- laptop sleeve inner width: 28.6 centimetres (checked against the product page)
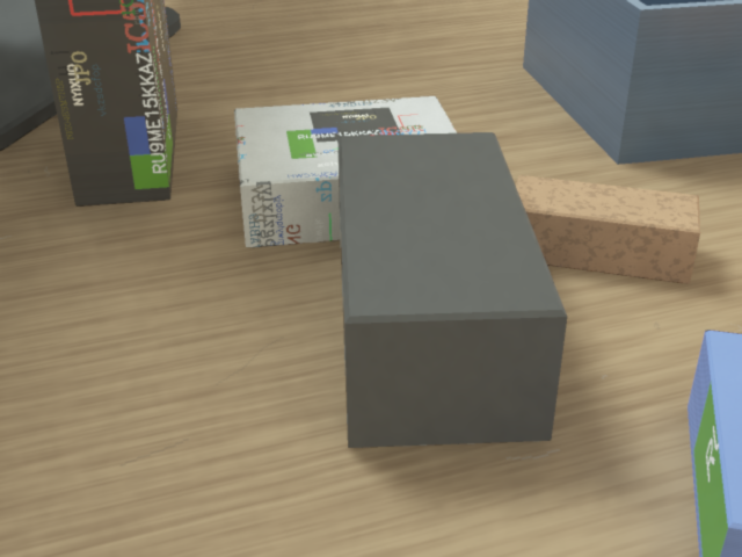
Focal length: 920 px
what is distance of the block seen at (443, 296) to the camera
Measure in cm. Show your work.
Actual size ≈ 5.5 cm
Endpoints: (342, 292), (555, 284)
Size in pixels = √((555 − 342)² + (292 − 284)²) = 213 px
Depth = focal length × actual size ÷ size in pixels = 920 × 5.5 ÷ 213 = 23.8 cm
